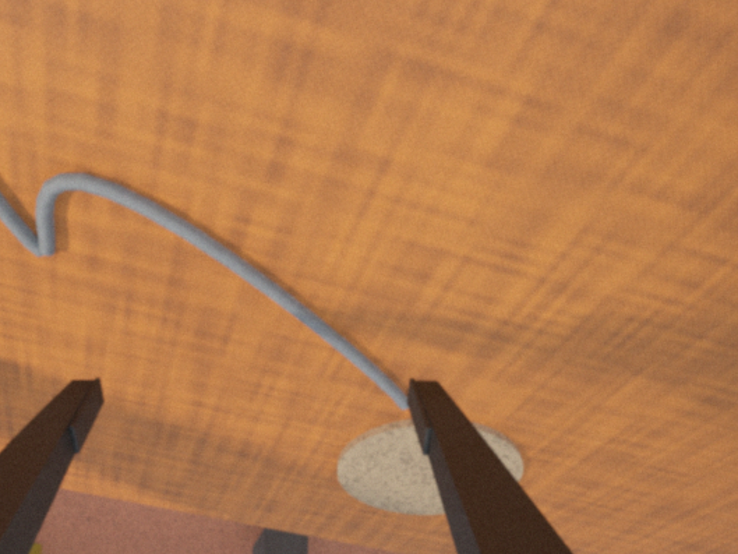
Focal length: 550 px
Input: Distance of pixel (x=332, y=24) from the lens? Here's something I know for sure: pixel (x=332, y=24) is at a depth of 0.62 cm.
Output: That 0.62 cm doesn't fit this picture. I'd estimate 14.4 cm.
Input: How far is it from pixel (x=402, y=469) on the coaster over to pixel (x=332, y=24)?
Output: 22.3 cm.
